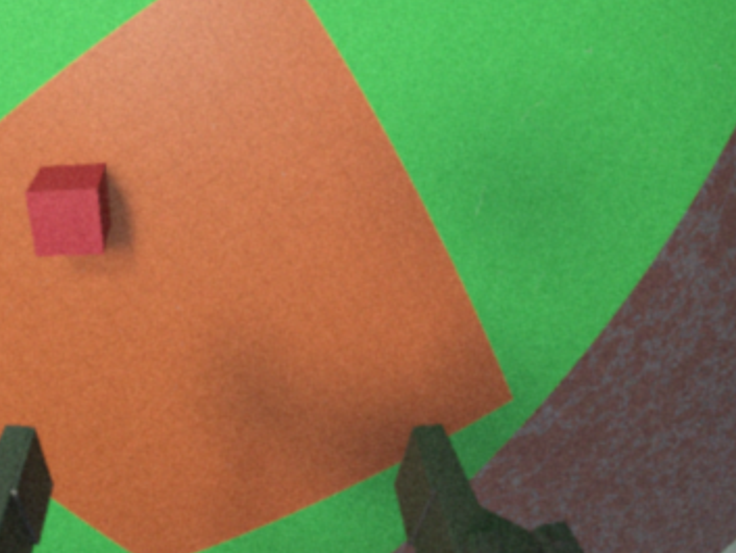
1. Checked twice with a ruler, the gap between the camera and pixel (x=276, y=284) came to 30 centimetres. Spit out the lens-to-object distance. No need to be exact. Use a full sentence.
The z-distance from the camera to pixel (x=276, y=284) is 30 centimetres.
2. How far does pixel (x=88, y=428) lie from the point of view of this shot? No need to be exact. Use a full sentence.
The distance between the lens and pixel (x=88, y=428) is 32 centimetres.
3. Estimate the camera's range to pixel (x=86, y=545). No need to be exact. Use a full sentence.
In camera coordinates, pixel (x=86, y=545) has a depth of 38 centimetres.
